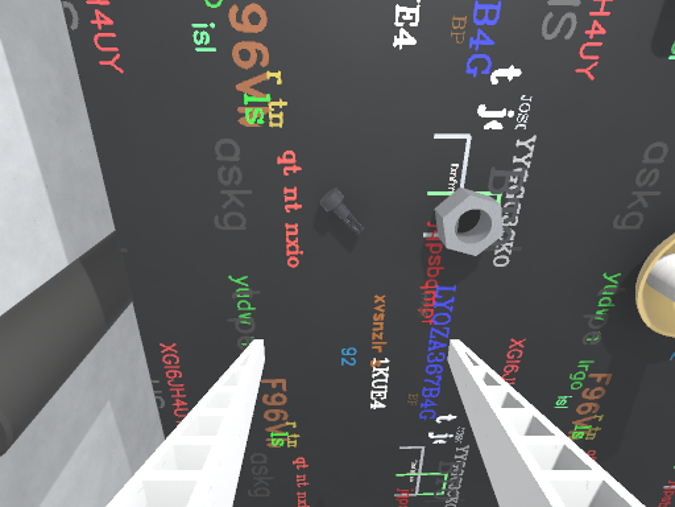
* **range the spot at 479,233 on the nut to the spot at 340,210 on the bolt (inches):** 4
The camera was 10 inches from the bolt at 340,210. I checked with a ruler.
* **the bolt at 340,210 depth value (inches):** 10
